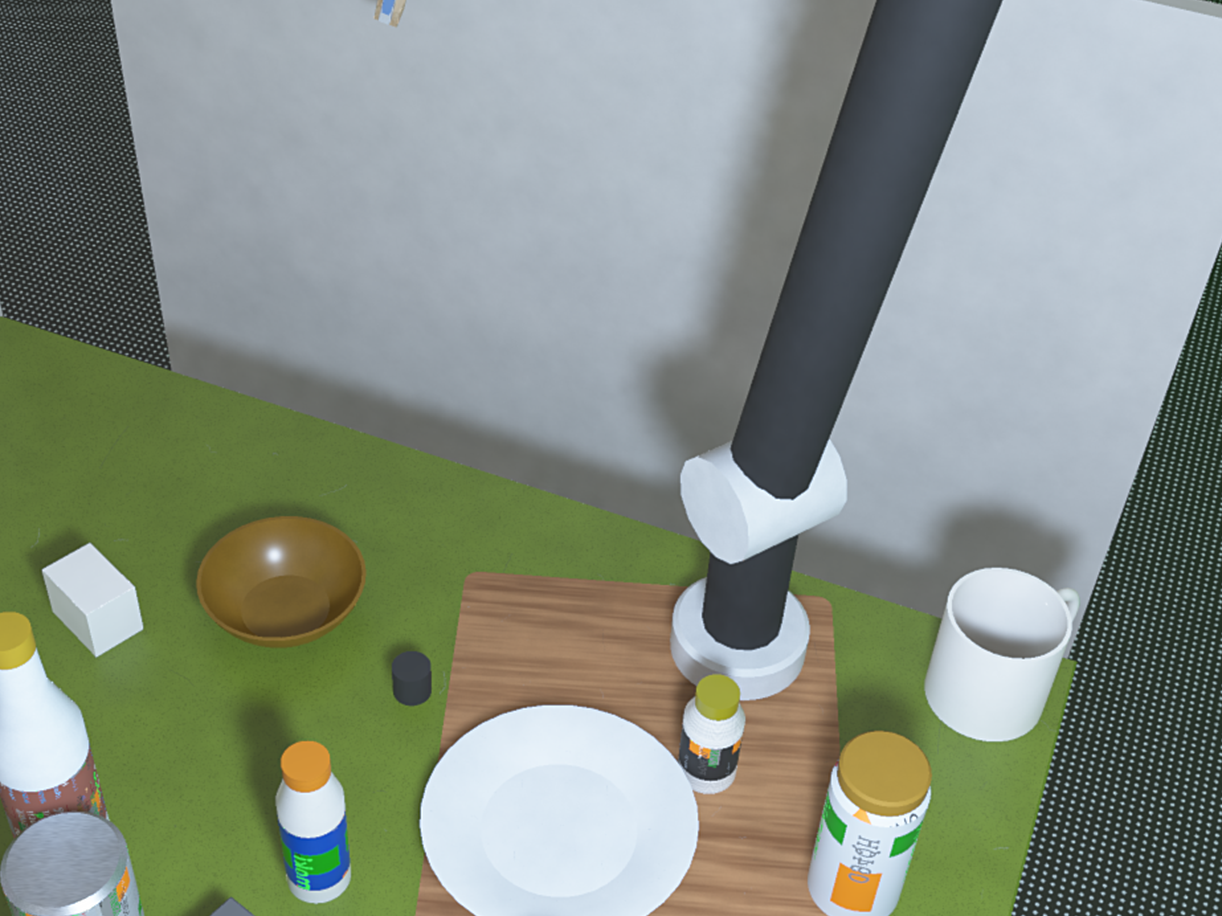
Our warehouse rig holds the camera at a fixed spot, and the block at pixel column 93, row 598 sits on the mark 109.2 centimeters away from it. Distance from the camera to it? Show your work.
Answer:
Depth = 109.2 cm (your figure)
There's nothing to calculate: the depth is 109.2 cm.
